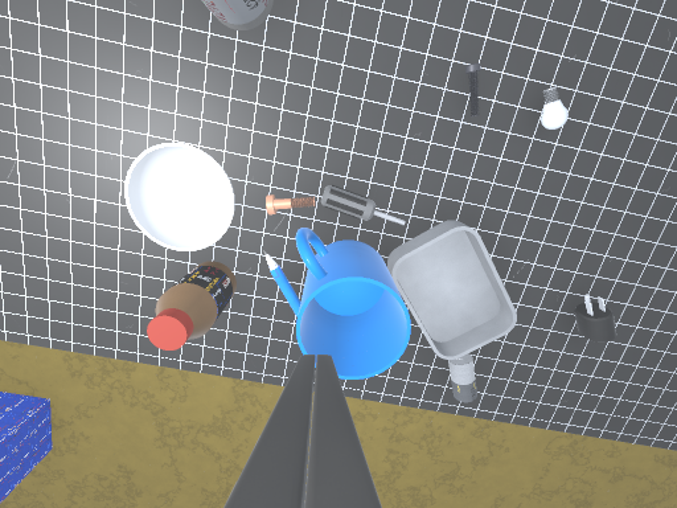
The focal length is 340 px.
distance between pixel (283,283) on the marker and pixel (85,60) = 266 mm
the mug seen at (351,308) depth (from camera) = 366 mm
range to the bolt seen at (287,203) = 322 mm
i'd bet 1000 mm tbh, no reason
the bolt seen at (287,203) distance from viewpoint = 322 mm
